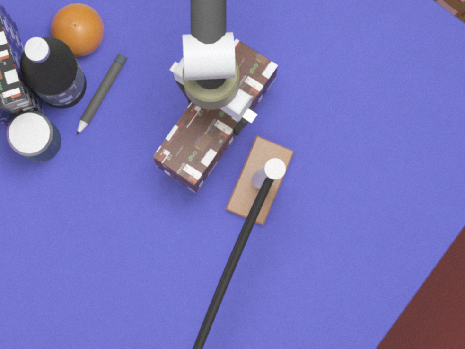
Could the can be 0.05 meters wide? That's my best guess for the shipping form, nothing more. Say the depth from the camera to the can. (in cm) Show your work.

Real size: about 6.5 cm
Opposite edges: (23, 156), (45, 116)
Apparent size = sqrt((45 - 23)^2 + (156 - 116)^2) = 46 px
Focal length: about 1050 px
Distance = focal length * real size / apparent size = 1050 * 6.5 / 46 = 148.4 cm
